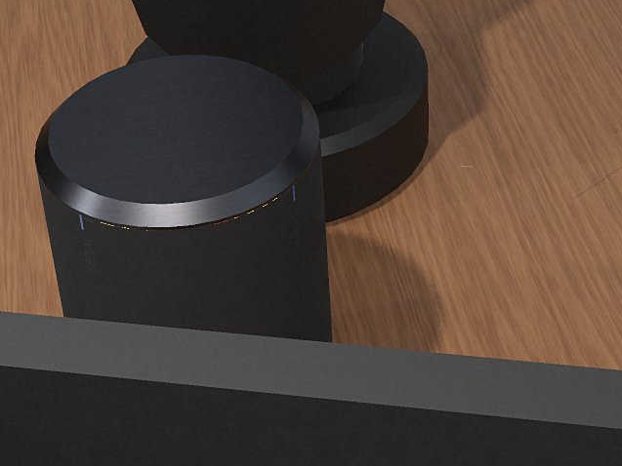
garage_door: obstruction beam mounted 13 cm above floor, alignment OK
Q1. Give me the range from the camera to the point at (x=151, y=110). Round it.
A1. about 46 cm

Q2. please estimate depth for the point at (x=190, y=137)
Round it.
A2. about 45 cm

